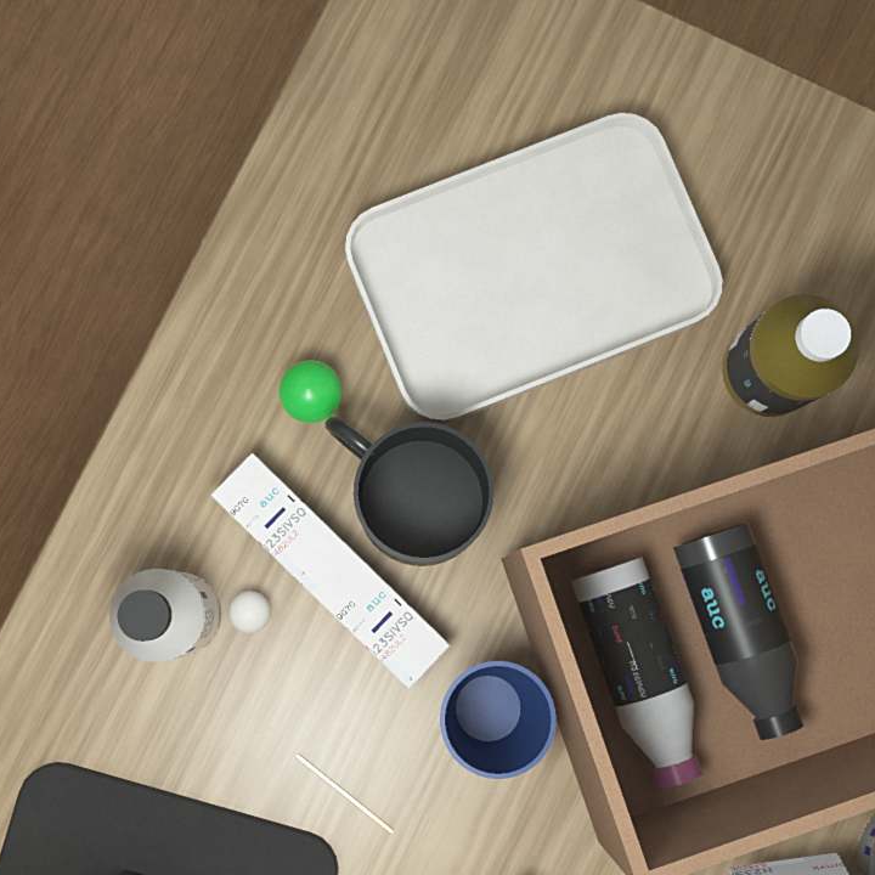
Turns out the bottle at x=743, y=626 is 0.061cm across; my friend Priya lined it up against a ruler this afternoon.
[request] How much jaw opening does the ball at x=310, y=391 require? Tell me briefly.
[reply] Something like 4.1cm.
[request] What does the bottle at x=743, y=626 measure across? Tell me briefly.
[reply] That 0.061cm doesn't fit this picture. I'd estimate 5.1cm.
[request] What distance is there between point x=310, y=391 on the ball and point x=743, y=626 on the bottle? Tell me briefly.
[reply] I'd say 32.1cm.
